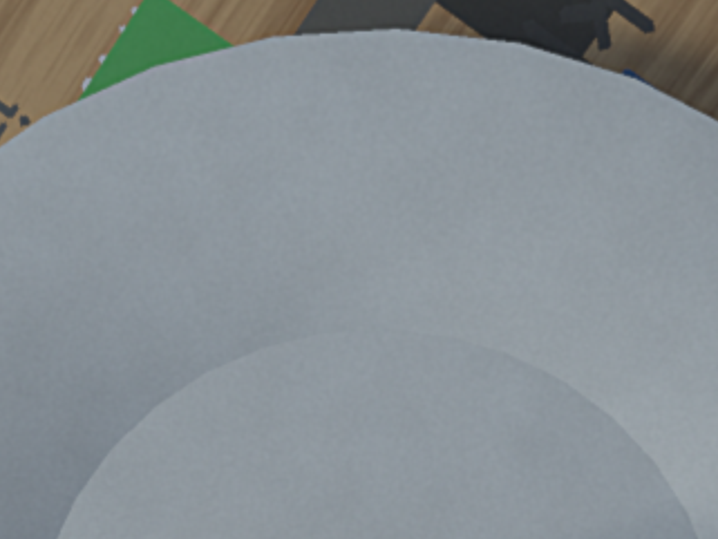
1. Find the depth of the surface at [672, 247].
137 mm.
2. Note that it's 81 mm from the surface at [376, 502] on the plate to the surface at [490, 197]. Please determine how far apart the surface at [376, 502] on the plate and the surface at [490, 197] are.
81 mm.
